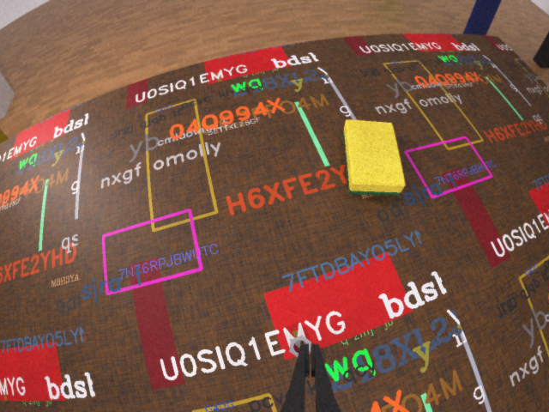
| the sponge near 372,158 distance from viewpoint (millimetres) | 334 |
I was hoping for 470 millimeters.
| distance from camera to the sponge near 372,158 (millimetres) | 334 |
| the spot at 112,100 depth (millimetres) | 441 |
